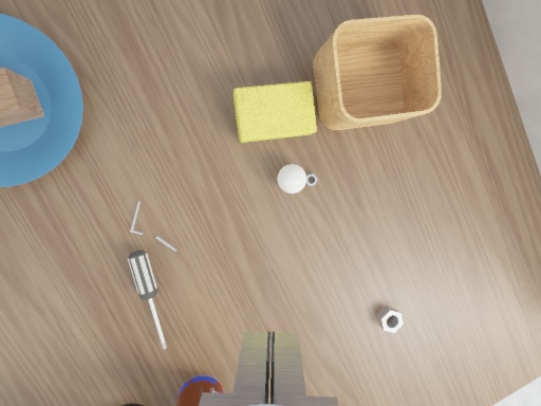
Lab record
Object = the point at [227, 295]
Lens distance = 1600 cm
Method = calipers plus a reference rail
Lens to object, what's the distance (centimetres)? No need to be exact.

It looks closer to 48 cm, so I'd double-check that 1600 cm.

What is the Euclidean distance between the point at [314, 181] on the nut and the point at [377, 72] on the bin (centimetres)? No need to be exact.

Around 18 cm.

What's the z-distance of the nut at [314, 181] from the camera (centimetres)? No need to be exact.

Around 47 cm.

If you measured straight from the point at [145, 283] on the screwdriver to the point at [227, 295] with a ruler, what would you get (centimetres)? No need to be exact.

Around 11 cm.

